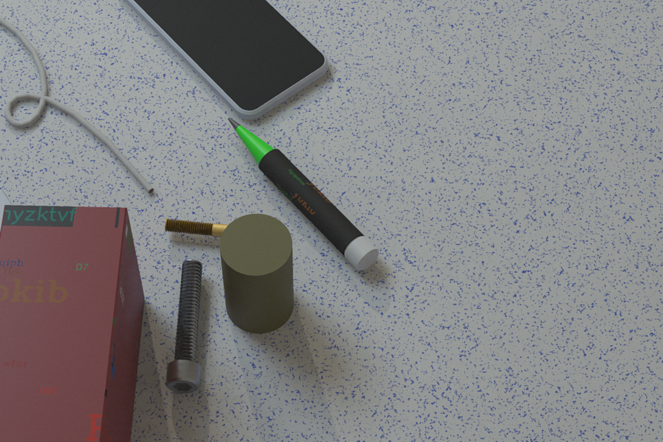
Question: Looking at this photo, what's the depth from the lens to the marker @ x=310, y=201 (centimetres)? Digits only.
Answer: 87

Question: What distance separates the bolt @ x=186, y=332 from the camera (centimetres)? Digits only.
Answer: 83

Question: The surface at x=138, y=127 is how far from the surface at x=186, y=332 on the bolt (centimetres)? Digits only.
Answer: 15

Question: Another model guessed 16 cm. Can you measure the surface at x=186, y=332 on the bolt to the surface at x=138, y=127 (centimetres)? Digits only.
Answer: 15

